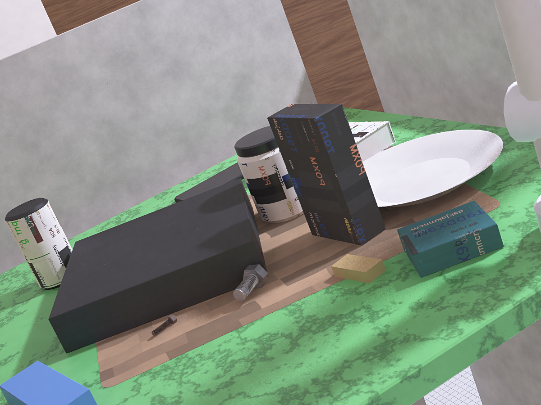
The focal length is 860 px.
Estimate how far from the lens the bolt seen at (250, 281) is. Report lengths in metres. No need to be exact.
Around 0.97 metres.
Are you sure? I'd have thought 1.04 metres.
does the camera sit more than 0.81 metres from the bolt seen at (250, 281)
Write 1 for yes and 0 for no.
1
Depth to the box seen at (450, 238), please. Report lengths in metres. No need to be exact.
Around 0.87 metres.
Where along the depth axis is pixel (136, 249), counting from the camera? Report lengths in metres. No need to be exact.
Around 1.11 metres.
